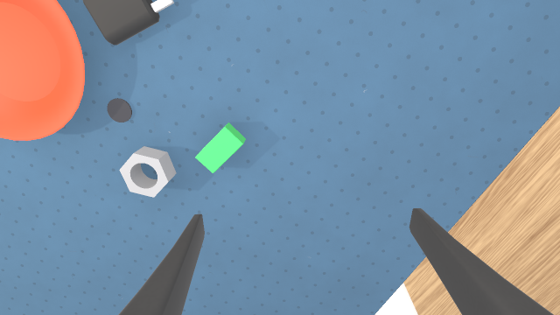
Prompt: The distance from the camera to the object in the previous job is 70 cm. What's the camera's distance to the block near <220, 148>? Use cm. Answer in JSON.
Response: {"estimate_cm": 26.7}

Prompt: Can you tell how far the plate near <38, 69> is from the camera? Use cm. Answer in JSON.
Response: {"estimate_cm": 26.4}

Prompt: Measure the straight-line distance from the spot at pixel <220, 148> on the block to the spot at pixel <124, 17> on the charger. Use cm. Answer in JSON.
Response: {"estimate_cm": 12.4}

